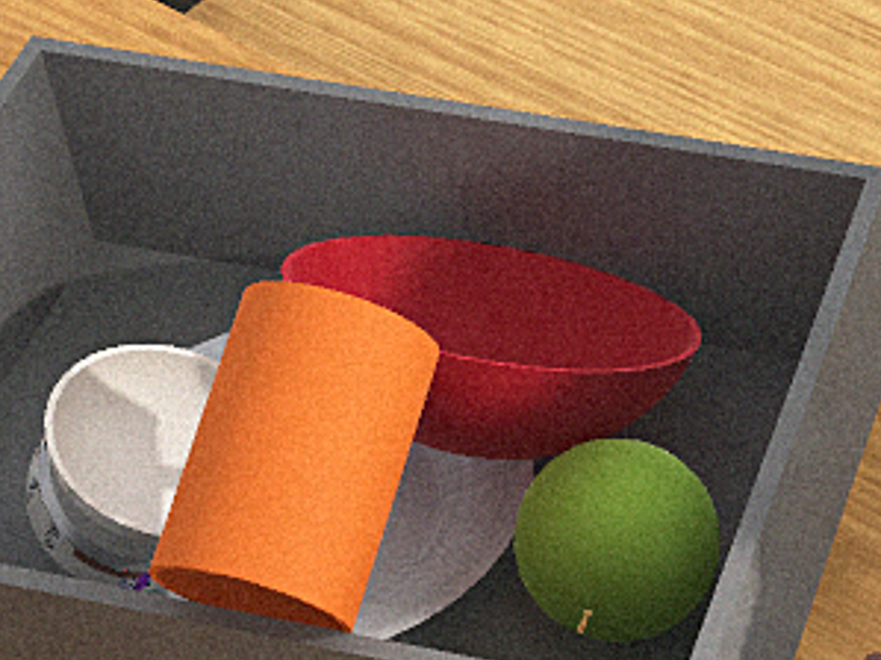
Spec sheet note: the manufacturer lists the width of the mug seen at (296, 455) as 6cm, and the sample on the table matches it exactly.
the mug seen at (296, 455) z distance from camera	81cm
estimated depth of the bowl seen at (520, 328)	102cm
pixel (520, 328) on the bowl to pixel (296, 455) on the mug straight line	22cm
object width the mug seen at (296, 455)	6cm
